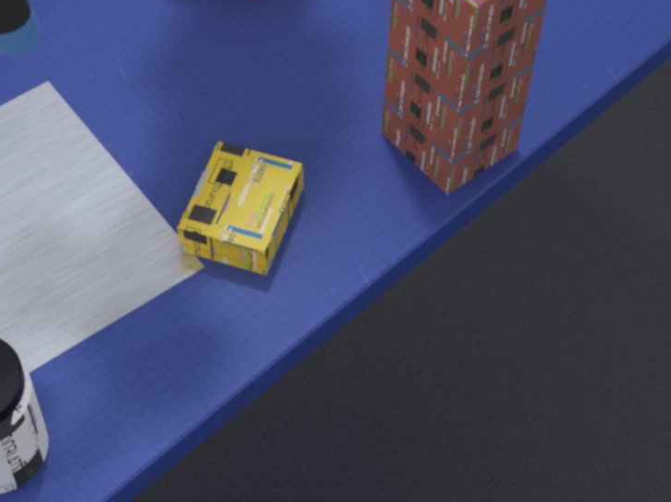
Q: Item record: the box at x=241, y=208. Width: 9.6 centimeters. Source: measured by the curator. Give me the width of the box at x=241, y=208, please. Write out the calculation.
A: True size ≈ 9.6 cm, as given
So the width is 9.6 cm.
